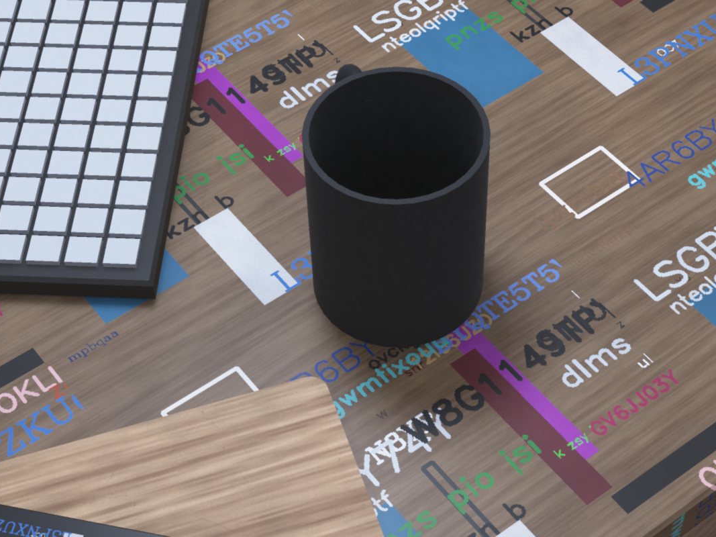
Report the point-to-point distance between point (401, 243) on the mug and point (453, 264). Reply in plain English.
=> ~36mm
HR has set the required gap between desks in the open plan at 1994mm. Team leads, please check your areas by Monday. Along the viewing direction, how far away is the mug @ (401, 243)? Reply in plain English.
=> Roughly 741mm from the viewpoint.
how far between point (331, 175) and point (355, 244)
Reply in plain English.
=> About 66mm apart.
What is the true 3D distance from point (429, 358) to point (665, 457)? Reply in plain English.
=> Straight line: 121mm.
